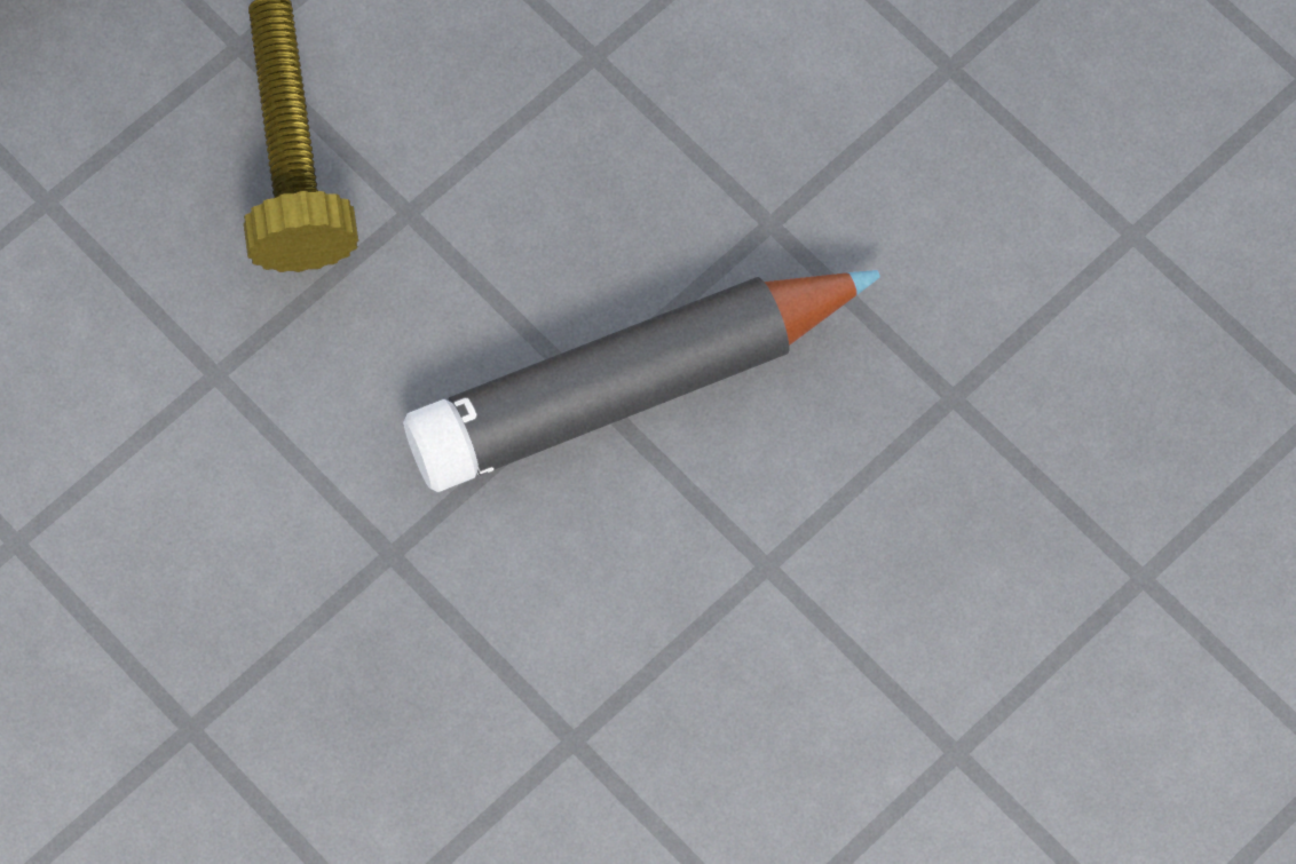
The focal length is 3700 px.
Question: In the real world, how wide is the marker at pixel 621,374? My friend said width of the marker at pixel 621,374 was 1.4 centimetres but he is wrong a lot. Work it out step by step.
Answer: Depth ≈ 62.4 cm
Edge pixels: (631, 326), (661, 403)
Size in the image = √((661 - 631)² + (403 - 326)²) = 83 px
Physical size = depth · size in the image / focal length = 62.4 · 83 / 3700 = 1.4 cm
